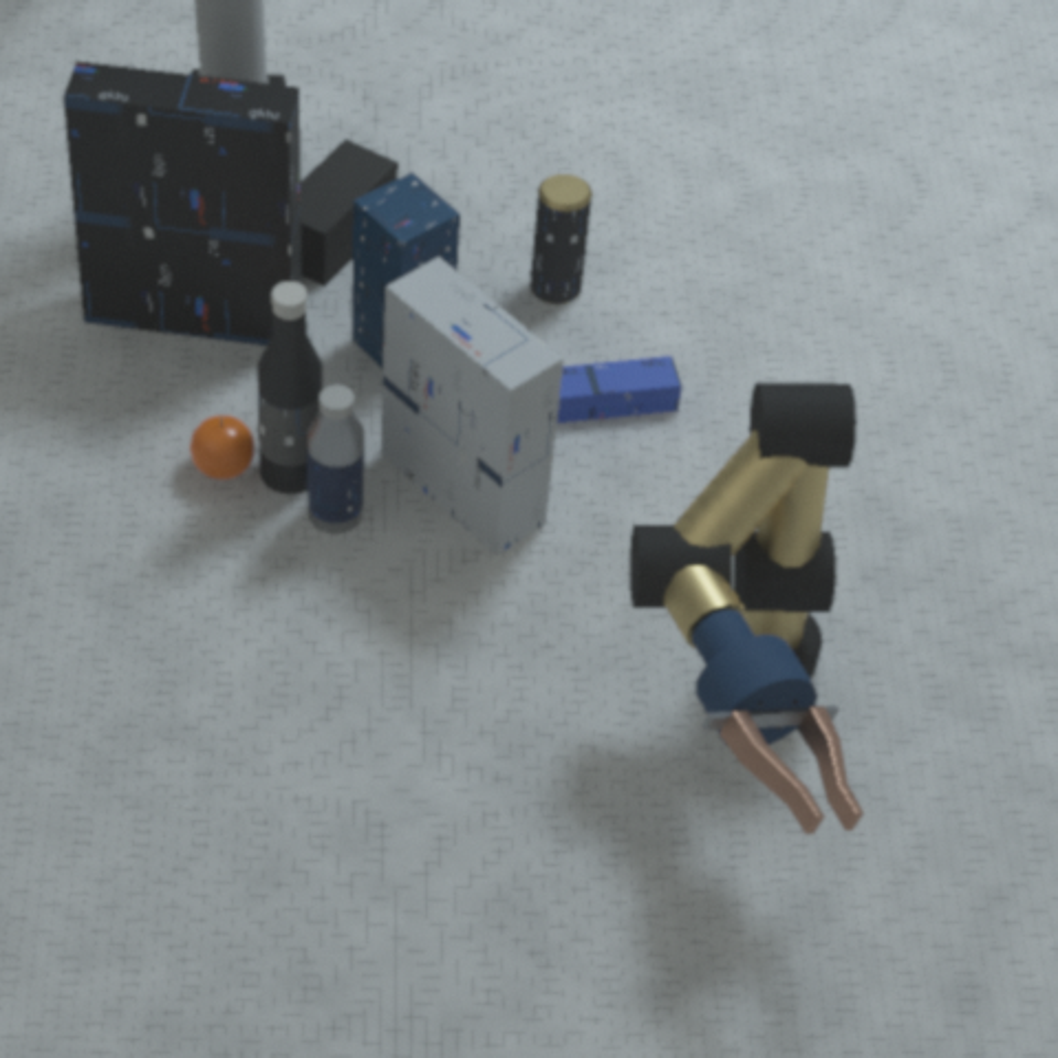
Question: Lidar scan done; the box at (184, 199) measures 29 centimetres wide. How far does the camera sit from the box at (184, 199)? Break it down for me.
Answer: Real size = 29.0 cm (given)
Edges: (73, 203), (298, 203)
Size in the image = 298 - 73 = 225 px
Focal length ≈ 2550 px
Distance from the camera = focal length × real size / size in the image = 2550 × 29.0 / 225 = 328.7 cm
